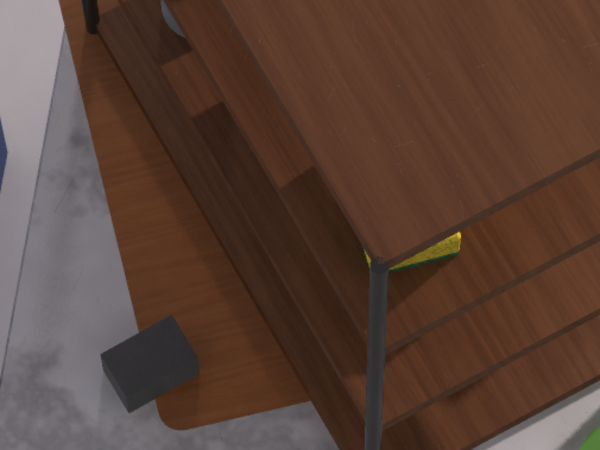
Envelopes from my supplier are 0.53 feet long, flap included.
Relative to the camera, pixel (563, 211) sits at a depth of 8.3 feet.
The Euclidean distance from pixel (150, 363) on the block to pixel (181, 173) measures 0.5 feet.
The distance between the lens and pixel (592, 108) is 7.8 feet.
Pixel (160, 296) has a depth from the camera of 9.5 feet.
